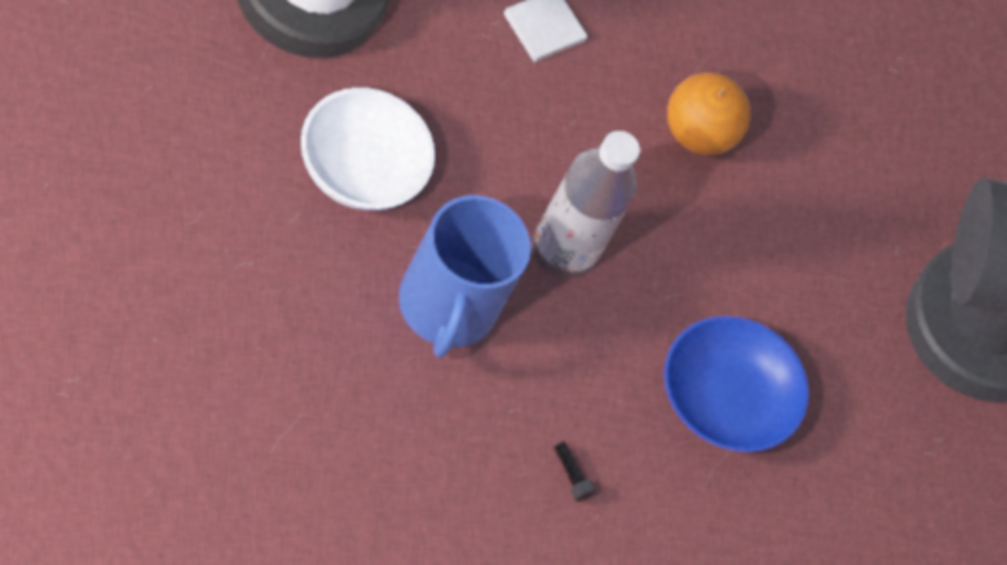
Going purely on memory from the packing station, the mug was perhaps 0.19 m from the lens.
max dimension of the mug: 0.13 m
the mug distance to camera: 4.17 m
